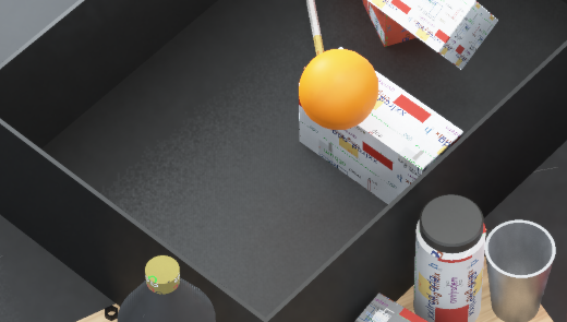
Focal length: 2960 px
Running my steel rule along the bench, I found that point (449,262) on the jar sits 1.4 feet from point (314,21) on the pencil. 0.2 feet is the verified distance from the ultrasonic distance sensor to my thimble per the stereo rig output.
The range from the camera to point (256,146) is 9.9 feet.
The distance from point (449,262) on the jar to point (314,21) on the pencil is 1.4 feet.
